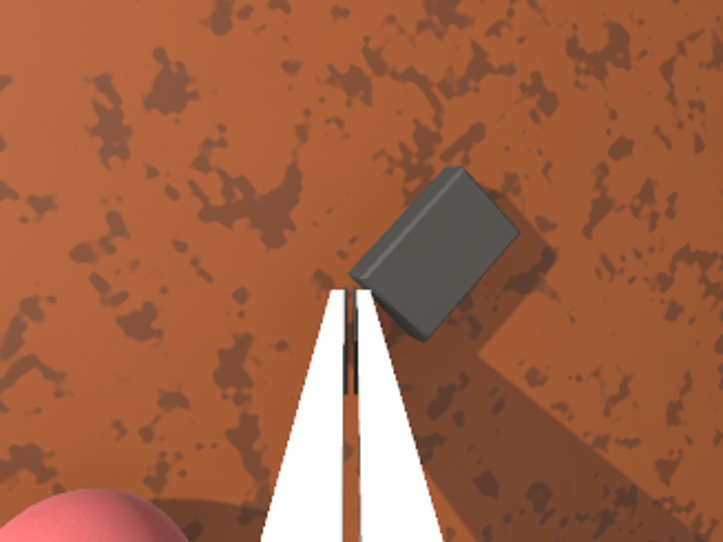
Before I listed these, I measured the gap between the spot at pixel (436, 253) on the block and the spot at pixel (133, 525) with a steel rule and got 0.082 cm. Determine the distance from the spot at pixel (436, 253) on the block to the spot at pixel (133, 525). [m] It looks closer to 0.082 m, so I'd double-check that 0.082 cm.
